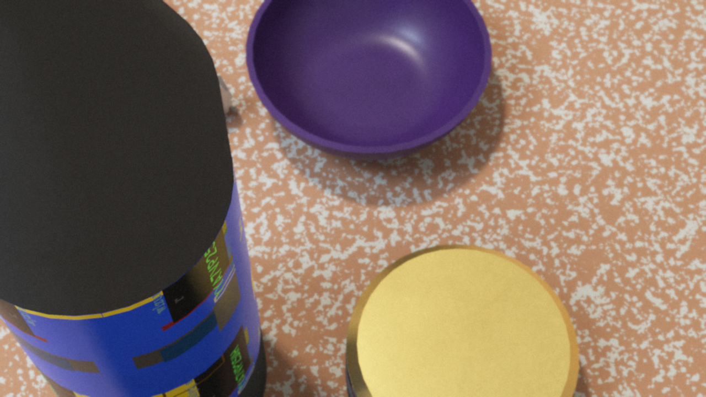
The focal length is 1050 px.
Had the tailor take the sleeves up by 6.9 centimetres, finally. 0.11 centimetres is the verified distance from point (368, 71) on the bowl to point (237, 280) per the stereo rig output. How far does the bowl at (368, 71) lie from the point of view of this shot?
approximately 47.5 centimetres

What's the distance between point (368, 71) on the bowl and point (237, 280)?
It looks closer to 19.3 centimetres, so I'd double-check that 0.11 centimetres.

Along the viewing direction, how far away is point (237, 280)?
approximately 30.5 centimetres

